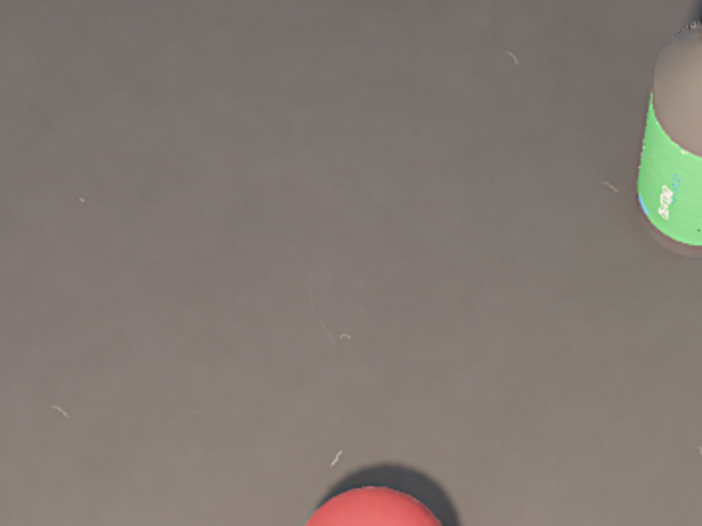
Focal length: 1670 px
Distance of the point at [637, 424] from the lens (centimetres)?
80.3
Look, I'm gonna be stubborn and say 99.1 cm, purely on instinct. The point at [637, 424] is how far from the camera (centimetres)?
80.3
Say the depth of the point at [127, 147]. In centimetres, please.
89
